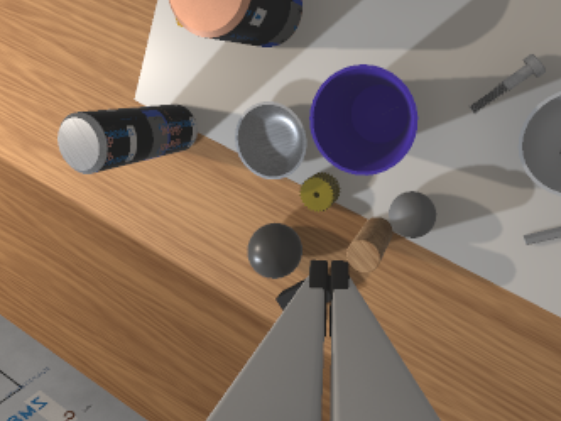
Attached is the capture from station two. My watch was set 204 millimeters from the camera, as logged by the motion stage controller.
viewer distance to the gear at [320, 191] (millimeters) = 405
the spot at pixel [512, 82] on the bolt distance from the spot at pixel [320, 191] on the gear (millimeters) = 194
